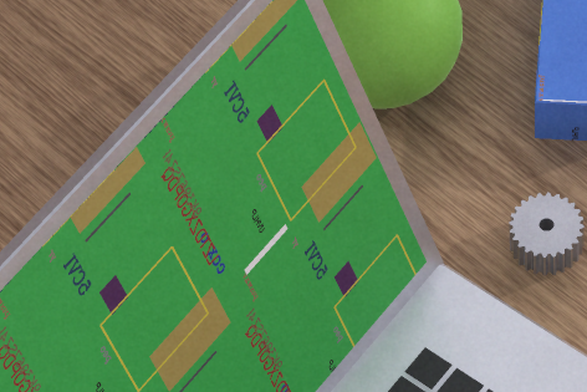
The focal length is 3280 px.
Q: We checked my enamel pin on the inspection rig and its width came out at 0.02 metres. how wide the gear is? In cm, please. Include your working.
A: Distance from the camera ≈ 160.9 cm
Edges: (510, 234), (583, 234)
Span in pixels = 583 - 510 = 73 px
True span = distance from the camera × span in pixels / focal length = 160.9 × 73 / 3280 = 3.6 cm
